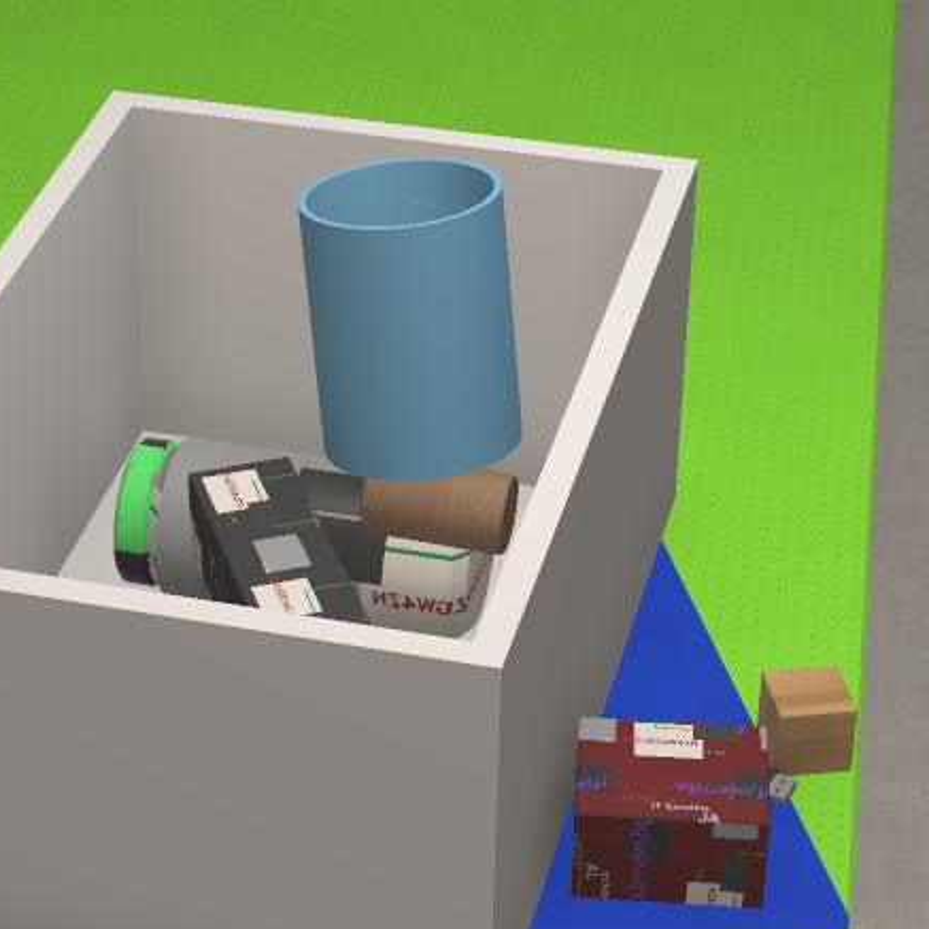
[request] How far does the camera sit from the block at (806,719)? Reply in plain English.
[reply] The z-distance from the camera to the block at (806,719) is 1.35 metres.
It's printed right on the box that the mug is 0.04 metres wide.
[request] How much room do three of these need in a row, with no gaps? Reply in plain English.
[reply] It works out to 0.12 metres.
